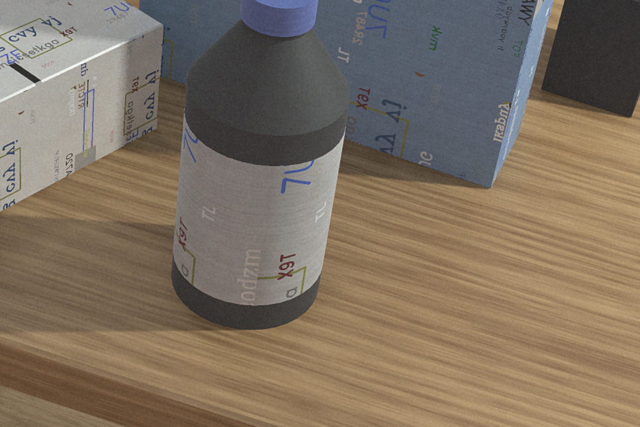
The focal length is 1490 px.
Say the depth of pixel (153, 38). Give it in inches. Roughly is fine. 28 inches.
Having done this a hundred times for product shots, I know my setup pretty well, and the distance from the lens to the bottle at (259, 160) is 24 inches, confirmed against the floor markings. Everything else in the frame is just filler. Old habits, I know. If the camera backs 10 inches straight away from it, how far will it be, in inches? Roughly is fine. 34 inches.
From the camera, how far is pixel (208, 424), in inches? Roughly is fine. 25 inches.
